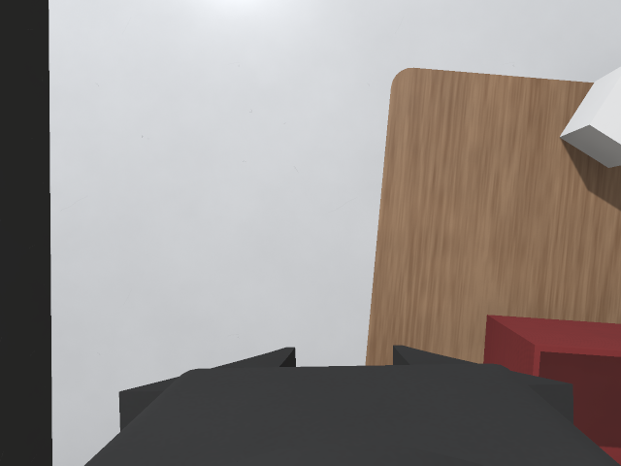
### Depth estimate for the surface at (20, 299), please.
Approx. 40.8 centimetres.

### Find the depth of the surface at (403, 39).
Approx. 28.8 centimetres.

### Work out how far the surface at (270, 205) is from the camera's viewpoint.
Approx. 30 centimetres.

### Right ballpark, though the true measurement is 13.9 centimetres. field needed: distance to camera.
13.9 centimetres.

